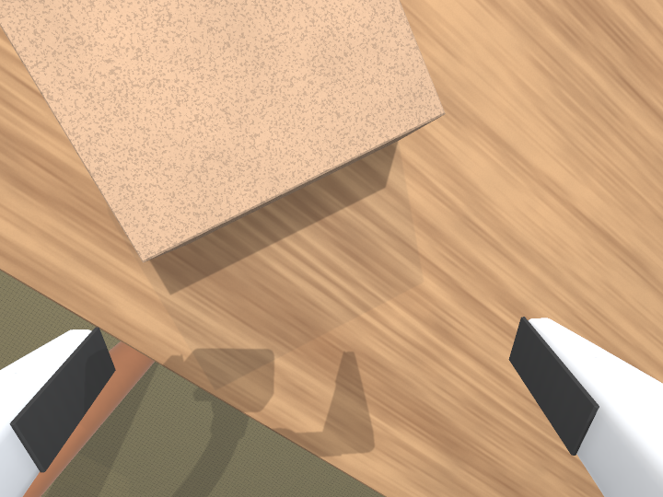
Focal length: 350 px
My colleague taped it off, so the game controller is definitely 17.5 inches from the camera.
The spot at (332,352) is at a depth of 8.9 inches.
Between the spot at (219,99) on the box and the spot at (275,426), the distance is 7.8 inches.
